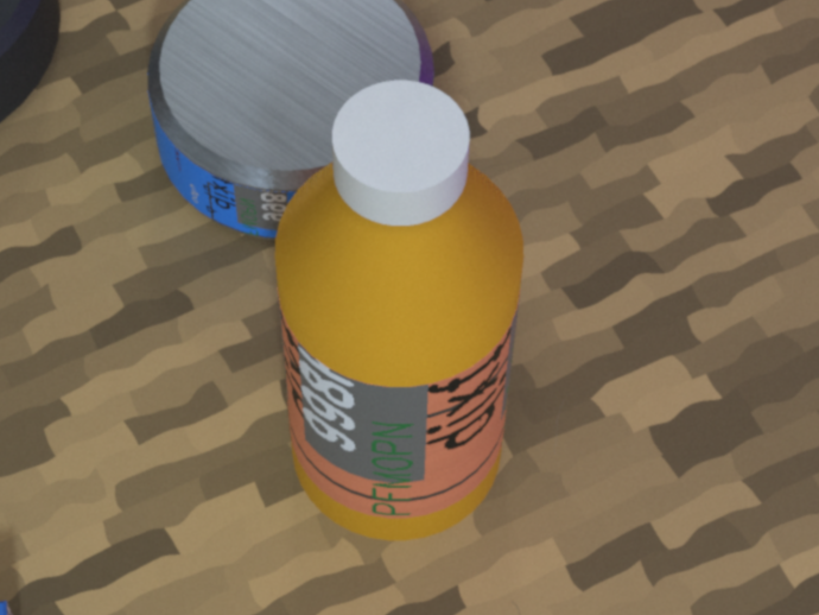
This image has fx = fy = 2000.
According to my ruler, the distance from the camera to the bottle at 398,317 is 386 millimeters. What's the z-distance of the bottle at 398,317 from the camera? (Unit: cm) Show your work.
Distance = 38.6 cm (from the question)
There's nothing to calculate: the depth is 38.6 cm.
